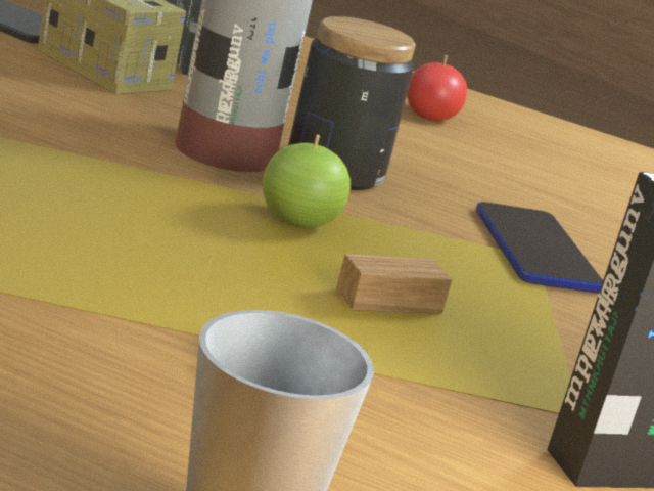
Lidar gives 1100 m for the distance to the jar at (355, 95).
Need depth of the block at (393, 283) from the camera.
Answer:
945 mm
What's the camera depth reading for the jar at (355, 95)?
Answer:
I think there's been a mix-up: it looks like 1124 mm, not 1100 m.
